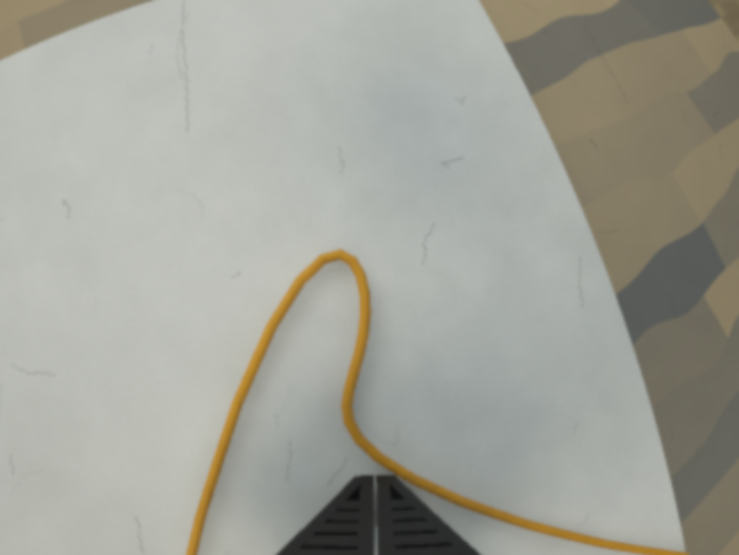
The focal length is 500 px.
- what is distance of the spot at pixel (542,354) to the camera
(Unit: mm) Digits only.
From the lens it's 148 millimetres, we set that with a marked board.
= 148
